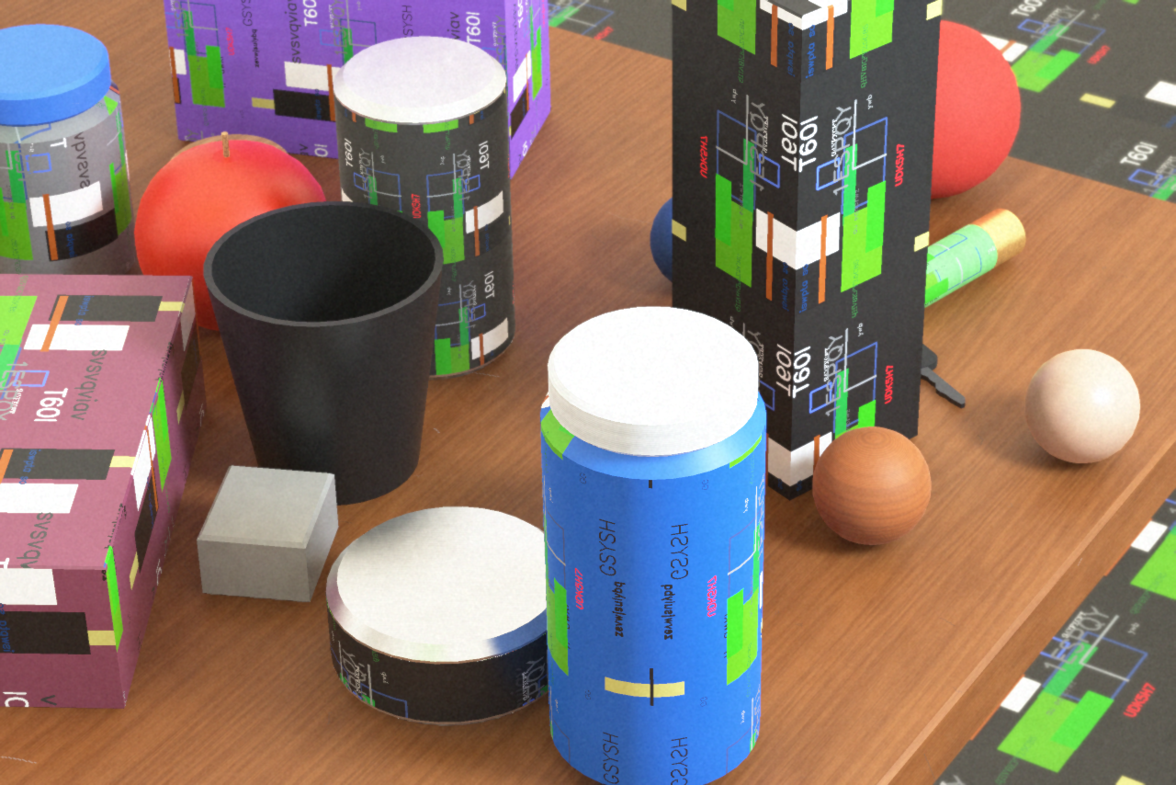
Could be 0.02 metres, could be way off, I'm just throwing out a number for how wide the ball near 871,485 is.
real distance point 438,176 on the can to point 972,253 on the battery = 0.235 metres.
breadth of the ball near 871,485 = 0.042 metres.
